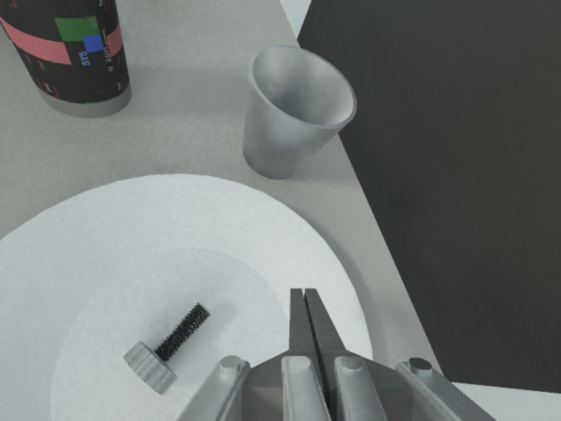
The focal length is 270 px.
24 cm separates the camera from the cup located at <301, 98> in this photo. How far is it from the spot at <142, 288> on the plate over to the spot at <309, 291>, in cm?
11.7 cm
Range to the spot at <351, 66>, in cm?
66.8 cm
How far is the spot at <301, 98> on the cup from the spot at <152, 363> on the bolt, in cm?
22.3 cm
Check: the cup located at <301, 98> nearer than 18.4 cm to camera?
no
